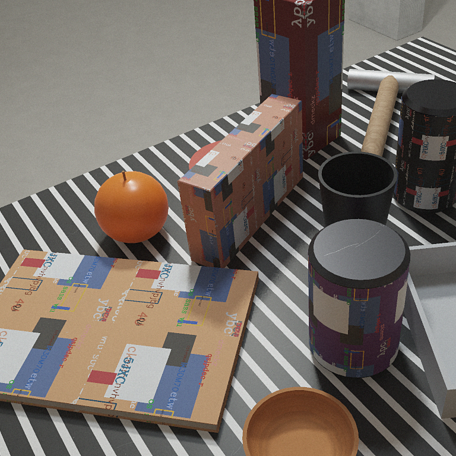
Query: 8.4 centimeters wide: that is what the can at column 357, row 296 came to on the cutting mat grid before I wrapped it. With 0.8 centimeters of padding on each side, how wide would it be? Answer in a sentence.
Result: Going by the figure you gave, it's 10 centimeters.
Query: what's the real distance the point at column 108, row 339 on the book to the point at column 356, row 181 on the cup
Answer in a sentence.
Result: I get 31.7 centimeters.
